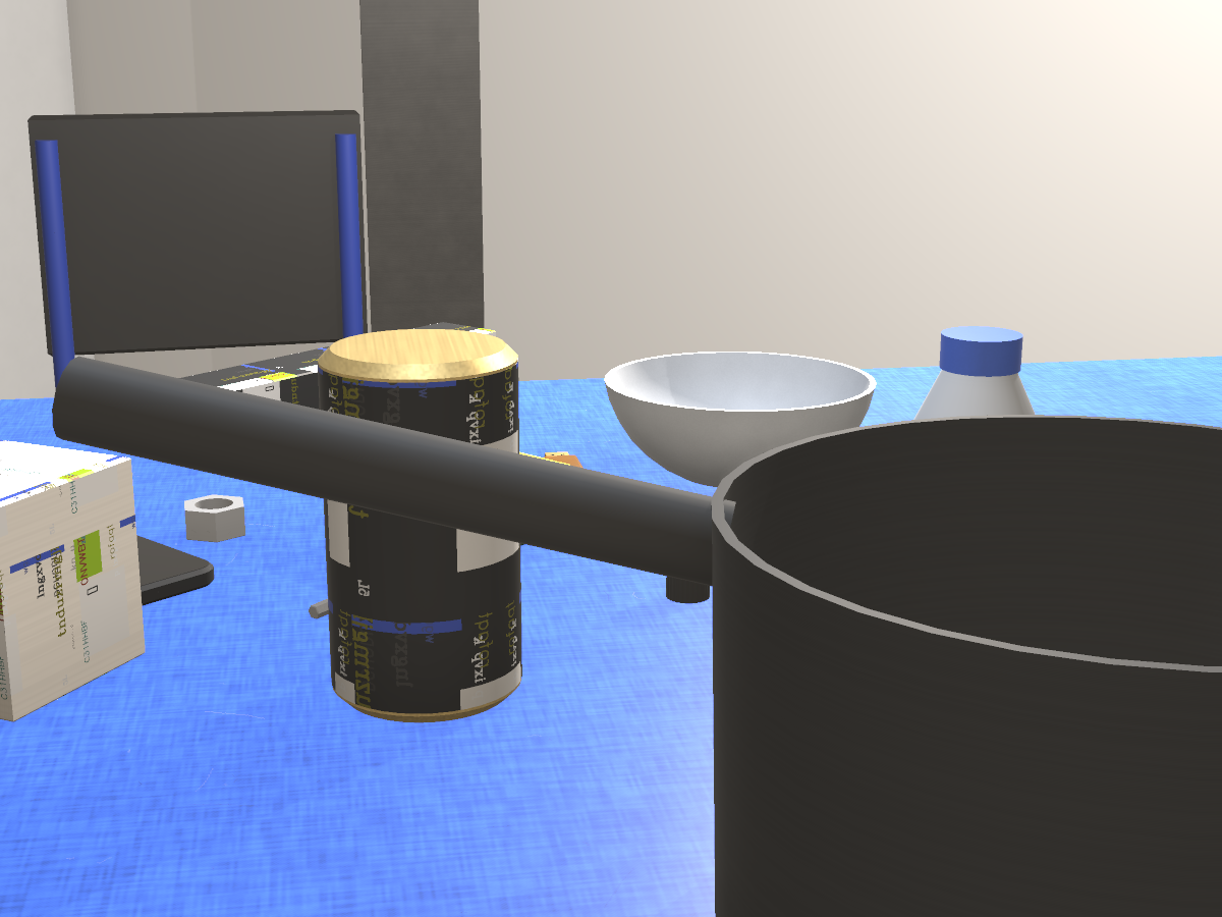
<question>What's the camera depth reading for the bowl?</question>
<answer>92.5cm</answer>
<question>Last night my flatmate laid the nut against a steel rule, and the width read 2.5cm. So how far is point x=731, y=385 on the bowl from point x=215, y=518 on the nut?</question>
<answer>29cm</answer>
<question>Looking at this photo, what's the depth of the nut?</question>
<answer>74.9cm</answer>
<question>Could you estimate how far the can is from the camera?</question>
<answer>55.3cm</answer>
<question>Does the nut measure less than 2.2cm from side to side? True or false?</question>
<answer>False</answer>
